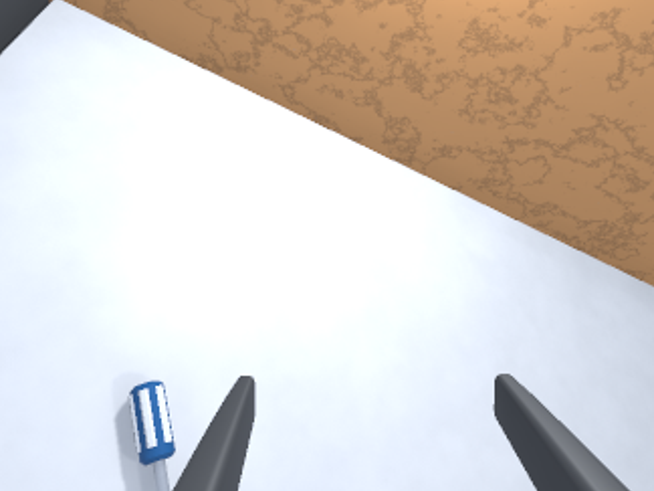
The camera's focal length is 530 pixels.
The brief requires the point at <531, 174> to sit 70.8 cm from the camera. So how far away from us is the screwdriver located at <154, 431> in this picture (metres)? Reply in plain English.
The distance from the camera to the screwdriver located at <154, 431> is 0.418 meters.
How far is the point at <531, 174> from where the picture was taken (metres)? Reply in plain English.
The point at <531, 174> has a depth from the camera of 0.634 meters.
